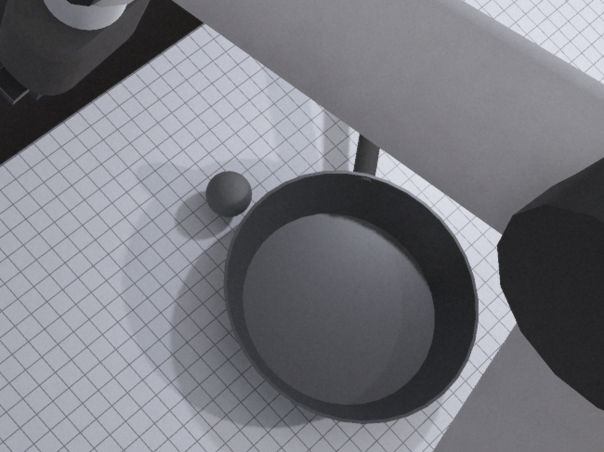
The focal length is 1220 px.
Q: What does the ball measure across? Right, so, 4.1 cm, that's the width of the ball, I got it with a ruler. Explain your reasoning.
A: Real span = 4.1 cm (given)
No estimate is needed, so the answer is 4.1 cm.
